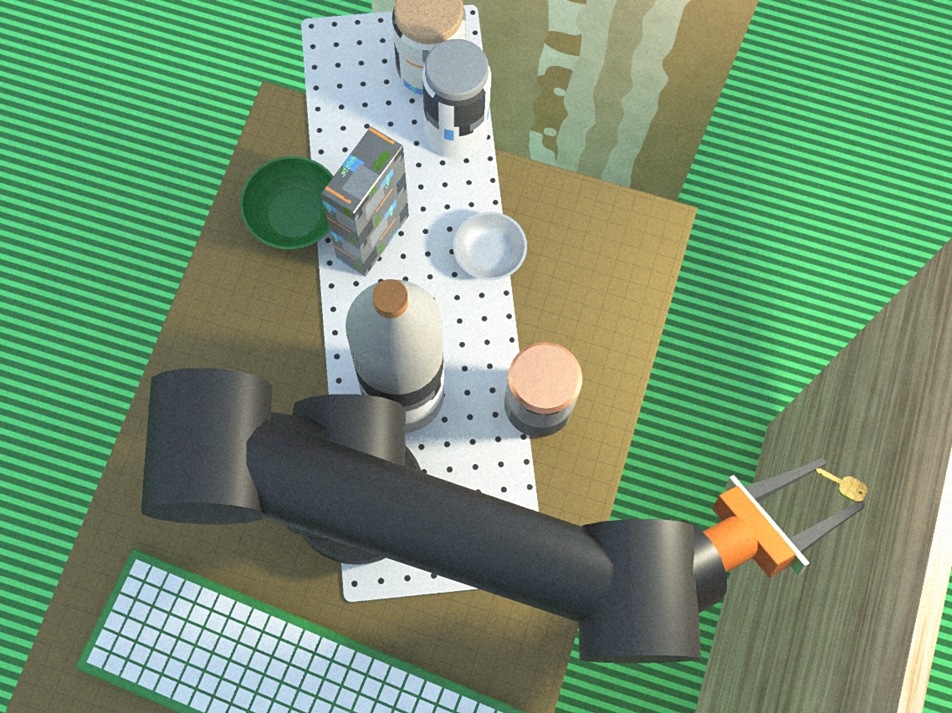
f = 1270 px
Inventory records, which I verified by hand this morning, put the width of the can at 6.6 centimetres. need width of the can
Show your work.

Physical size = 6.6 cm (given)
There's nothing to calculate: the width is 6.6 cm.
